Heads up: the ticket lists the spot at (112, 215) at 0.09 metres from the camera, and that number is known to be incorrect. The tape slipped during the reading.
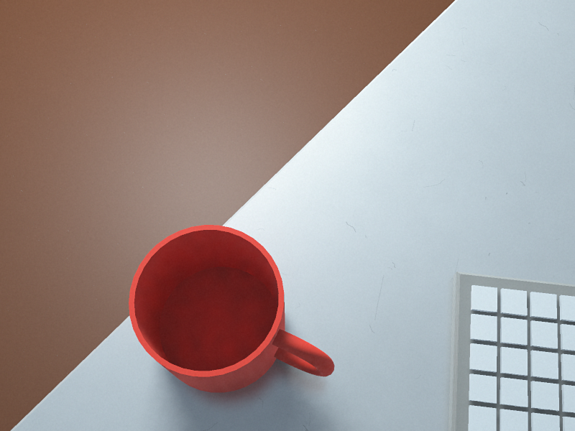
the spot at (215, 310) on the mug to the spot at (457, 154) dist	0.21 metres.
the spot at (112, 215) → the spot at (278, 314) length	0.97 metres.
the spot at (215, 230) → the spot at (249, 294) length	0.08 metres.
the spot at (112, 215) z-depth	1.28 metres.
